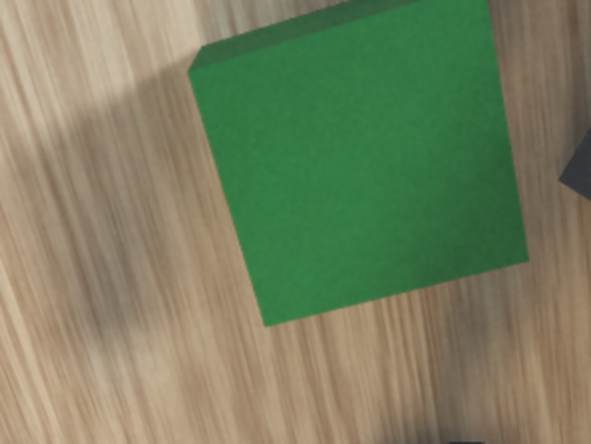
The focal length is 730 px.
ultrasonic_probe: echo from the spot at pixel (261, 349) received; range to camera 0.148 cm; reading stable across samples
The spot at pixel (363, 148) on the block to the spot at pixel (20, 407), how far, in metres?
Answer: 0.098 m.
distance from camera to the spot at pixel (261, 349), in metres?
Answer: Roughly 0.148 m. The 0.148 cm figure must have the wrong number or unit.
